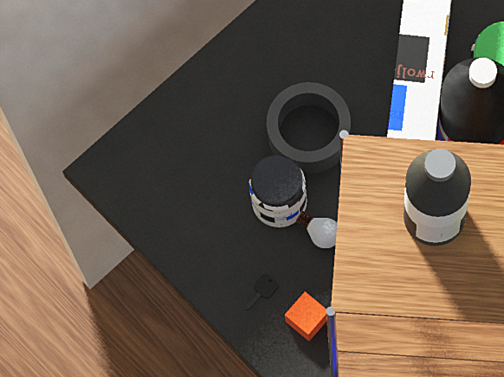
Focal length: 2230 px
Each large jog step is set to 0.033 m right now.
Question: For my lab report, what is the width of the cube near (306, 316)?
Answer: 0.04 m

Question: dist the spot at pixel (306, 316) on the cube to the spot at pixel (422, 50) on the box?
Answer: 0.35 m

